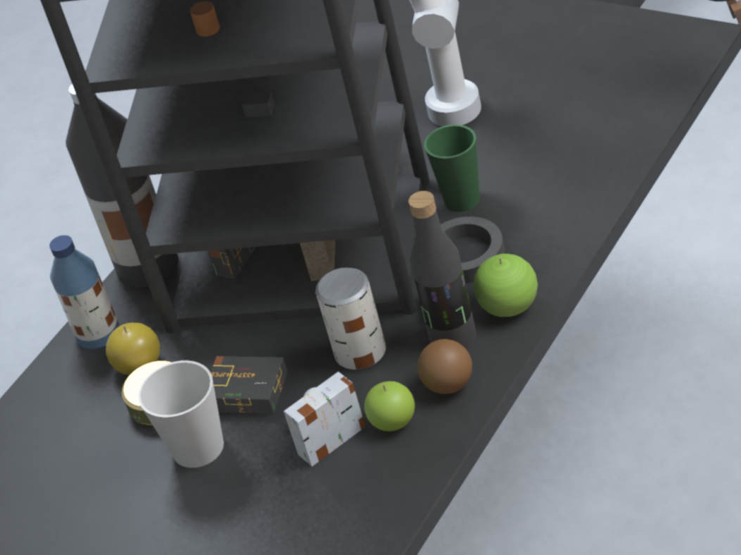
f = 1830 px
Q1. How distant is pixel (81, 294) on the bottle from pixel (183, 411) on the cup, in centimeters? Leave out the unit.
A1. 23

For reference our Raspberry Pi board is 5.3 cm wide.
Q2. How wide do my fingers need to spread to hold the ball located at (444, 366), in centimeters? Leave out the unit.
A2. 6

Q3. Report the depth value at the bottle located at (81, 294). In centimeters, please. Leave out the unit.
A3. 235

